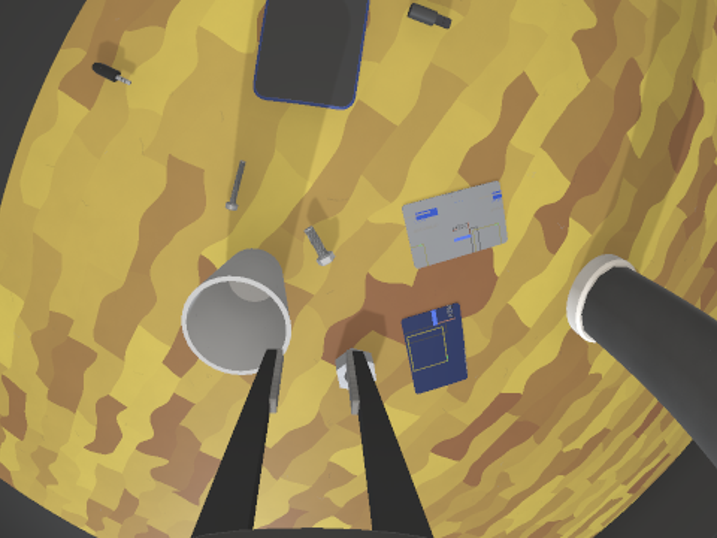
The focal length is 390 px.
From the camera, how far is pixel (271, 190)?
27.9 cm
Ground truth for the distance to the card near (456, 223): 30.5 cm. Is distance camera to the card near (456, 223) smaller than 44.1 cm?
Yes
